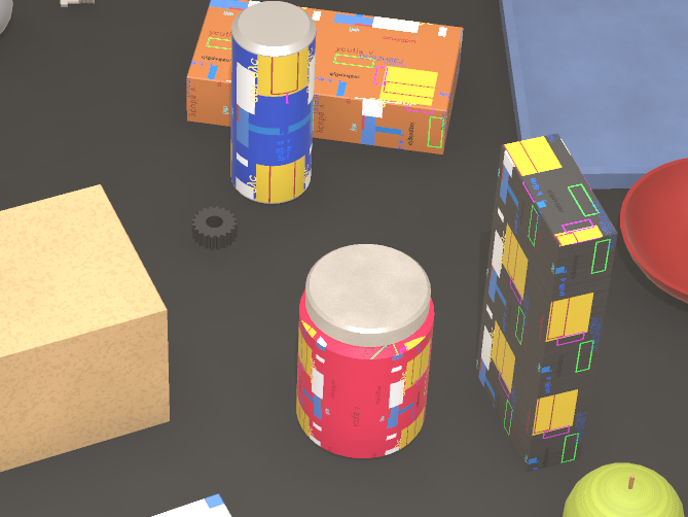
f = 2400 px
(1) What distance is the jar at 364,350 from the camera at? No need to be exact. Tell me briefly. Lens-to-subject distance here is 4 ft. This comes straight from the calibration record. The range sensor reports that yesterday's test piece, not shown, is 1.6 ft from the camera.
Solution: The jar at 364,350 is at a depth of 4 ft.
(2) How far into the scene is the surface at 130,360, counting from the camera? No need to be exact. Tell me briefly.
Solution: The distance from the camera to the surface at 130,360 is 4 ft.
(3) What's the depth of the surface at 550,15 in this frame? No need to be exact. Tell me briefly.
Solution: The range from the camera to the surface at 550,15 is 5 ft.
